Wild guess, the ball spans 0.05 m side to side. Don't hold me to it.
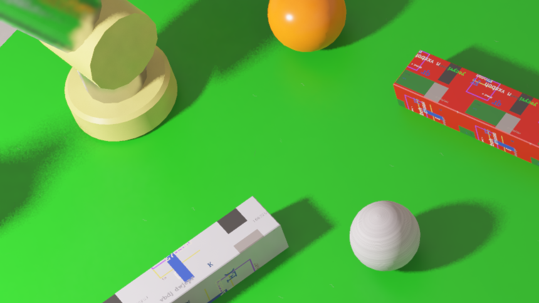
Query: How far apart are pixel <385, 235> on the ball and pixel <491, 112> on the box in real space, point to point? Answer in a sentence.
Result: A straight line from pixel <385, 235> on the ball to pixel <491, 112> on the box would be 0.17 m long.
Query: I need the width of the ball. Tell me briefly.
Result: For the ball, the width is 0.06 m.
